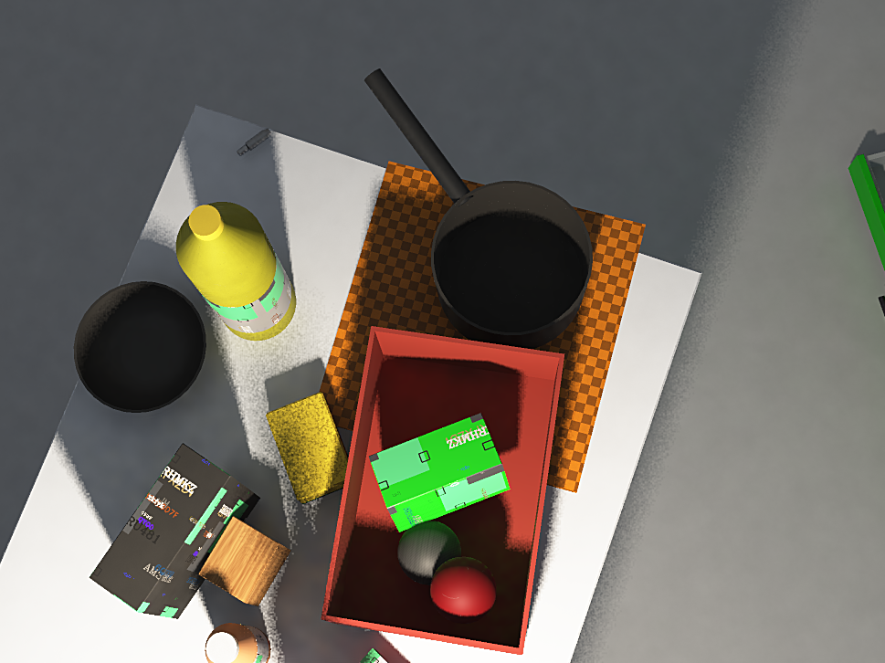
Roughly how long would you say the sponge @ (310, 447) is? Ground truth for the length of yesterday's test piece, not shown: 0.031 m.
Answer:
approximately 0.11 m
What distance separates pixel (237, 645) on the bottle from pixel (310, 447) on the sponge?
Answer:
approximately 0.24 m
